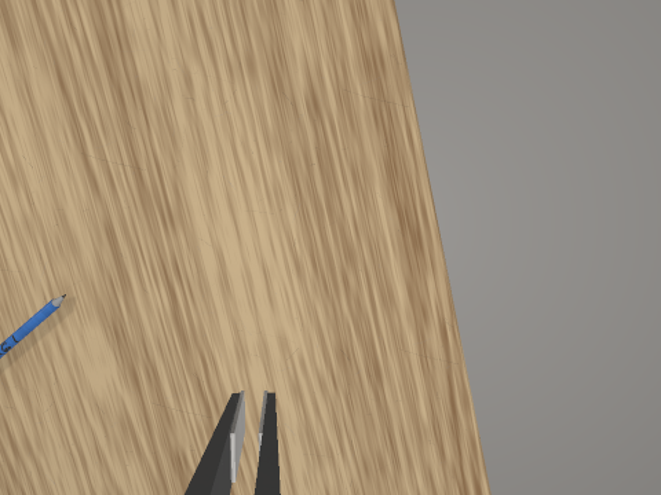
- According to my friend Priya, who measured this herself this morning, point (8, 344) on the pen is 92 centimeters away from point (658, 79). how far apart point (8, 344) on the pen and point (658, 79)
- 92 centimeters
